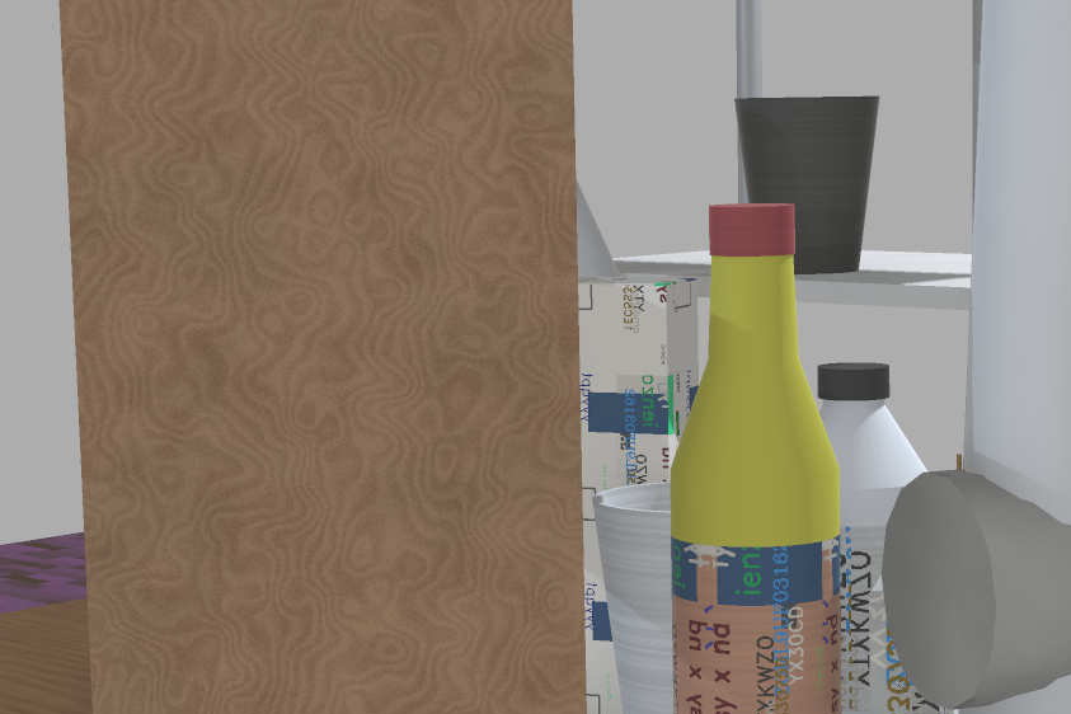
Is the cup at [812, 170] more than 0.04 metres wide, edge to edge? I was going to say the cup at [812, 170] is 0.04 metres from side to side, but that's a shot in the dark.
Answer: yep
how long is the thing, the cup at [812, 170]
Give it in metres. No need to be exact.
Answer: 0.08
